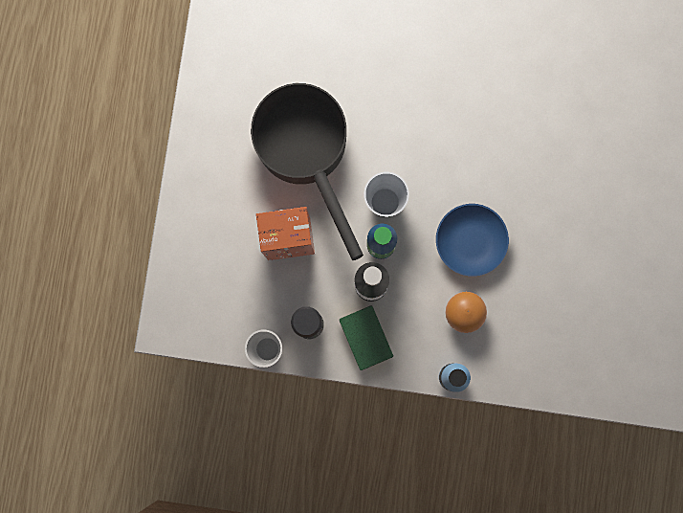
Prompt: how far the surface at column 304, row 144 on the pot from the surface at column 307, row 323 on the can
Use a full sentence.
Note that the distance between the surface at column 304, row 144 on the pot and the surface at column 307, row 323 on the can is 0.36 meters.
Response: Taking depth into account, the surface at column 304, row 144 on the pot and the surface at column 307, row 323 on the can are 0.36 meters apart.

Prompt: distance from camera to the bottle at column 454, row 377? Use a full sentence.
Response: The camera sees the bottle at column 454, row 377 at a depth of 2.1 meters.

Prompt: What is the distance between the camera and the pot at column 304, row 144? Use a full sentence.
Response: The distance from the camera to the pot at column 304, row 144 is 2.26 meters.

